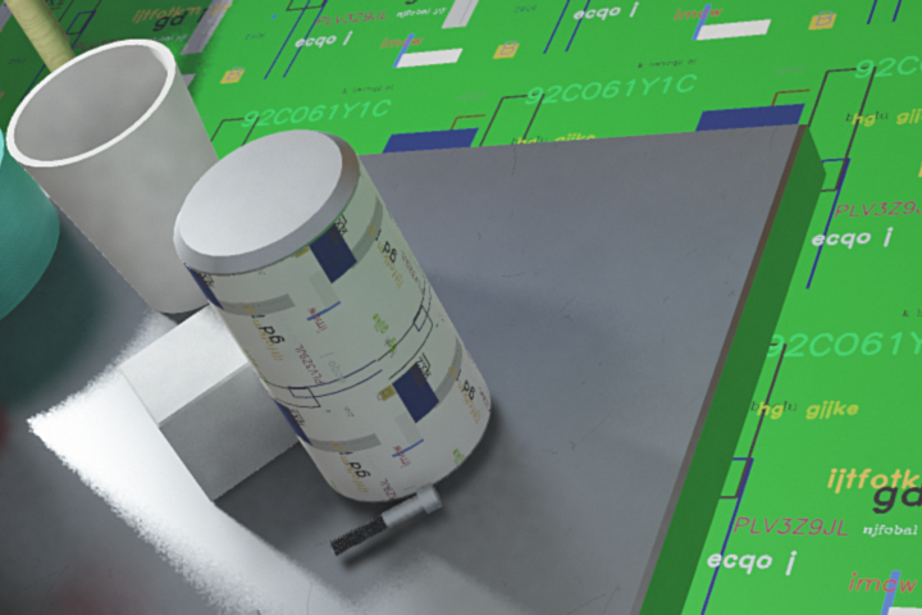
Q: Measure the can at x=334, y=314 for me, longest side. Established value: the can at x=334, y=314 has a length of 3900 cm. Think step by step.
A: 3900 cm can't be right, so I'll go by the picture.
Depth ≈ 75.5 cm
Edge pixels: (233, 151), (446, 477)
Apparent size = √((446 − 233)² + (477 − 151)²) = 389 px
Focal length ≈ 2240 px
Actual size = depth × apparent size ÷ focal length = 75.5 × 389 ÷ 2240 = 13.1 cm
